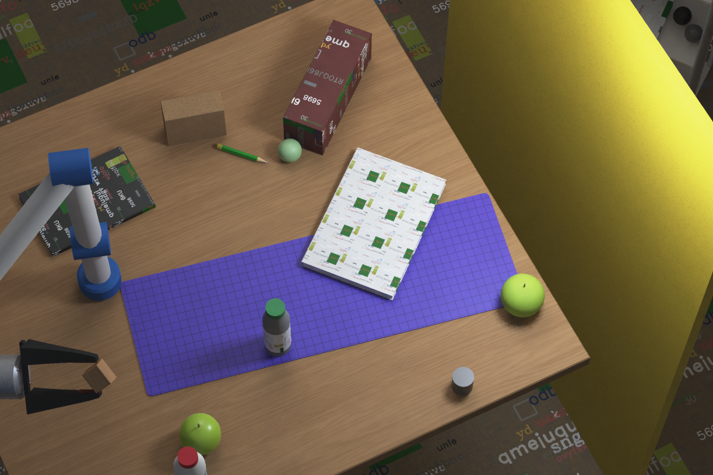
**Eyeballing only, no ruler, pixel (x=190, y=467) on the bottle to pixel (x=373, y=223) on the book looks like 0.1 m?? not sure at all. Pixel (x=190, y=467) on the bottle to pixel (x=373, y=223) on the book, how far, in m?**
They're about 0.54 m apart.

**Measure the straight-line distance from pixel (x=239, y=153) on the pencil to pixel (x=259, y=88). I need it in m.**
Straight line: 0.14 m.

